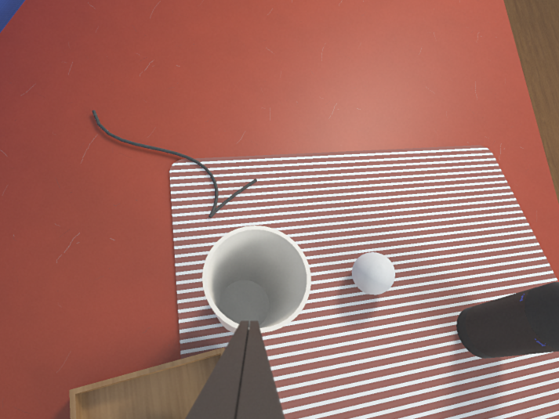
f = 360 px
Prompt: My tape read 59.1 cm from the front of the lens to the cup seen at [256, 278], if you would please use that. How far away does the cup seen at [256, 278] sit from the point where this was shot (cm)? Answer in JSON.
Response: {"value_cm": 59.1}

